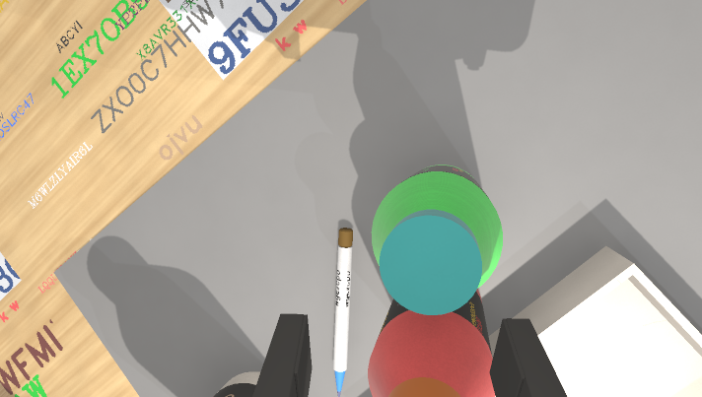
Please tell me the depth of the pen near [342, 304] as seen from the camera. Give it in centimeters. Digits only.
27.2
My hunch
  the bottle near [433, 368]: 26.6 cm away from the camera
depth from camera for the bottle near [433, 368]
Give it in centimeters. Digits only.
15.9
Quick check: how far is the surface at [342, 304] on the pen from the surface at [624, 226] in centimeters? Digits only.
16.7
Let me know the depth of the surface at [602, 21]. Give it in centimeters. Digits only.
23.1
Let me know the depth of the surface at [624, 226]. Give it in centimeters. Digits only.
23.9
